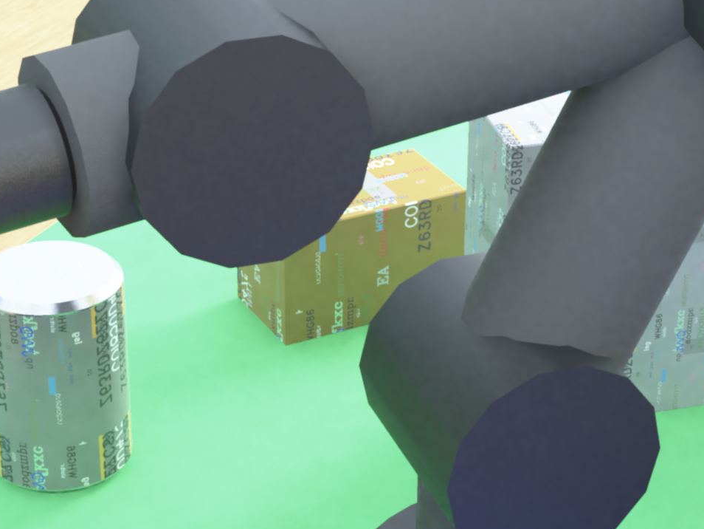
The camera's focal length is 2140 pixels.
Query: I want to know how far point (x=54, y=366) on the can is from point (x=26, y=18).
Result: 121 inches.
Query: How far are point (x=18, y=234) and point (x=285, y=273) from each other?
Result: 83.3 inches.
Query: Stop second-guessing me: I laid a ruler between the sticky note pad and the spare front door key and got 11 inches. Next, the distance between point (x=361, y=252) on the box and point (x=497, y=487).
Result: 13.6 inches.
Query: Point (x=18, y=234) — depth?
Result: 128.1 inches.
